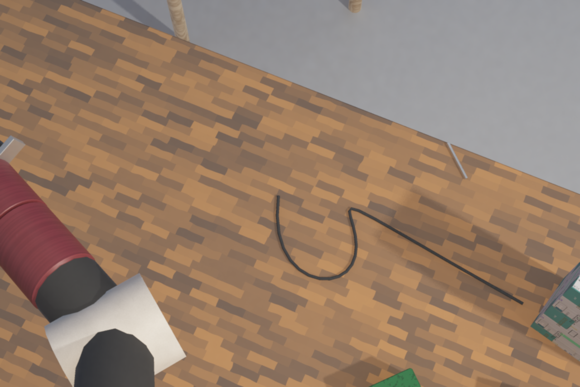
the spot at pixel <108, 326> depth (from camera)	0.739 m
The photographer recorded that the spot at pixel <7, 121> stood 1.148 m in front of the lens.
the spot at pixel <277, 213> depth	1.101 m
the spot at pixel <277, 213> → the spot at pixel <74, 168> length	0.245 m
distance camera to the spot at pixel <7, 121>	1.148 m
